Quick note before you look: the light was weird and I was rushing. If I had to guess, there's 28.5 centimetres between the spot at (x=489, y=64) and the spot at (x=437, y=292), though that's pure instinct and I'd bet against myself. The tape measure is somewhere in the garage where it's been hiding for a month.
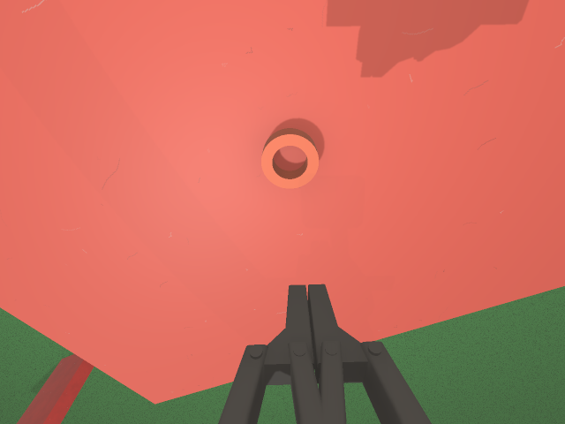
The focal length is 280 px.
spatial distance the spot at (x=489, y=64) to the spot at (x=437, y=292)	26.5 centimetres
